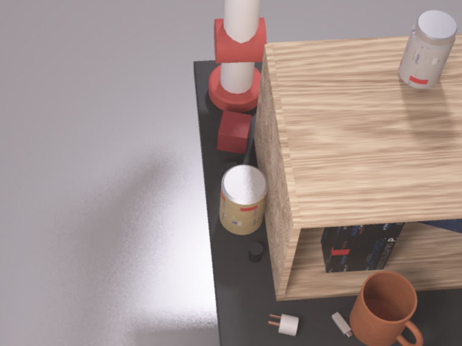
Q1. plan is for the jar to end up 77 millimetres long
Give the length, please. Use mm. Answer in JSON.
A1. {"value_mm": 120}

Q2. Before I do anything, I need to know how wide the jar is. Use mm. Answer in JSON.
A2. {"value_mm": 60}

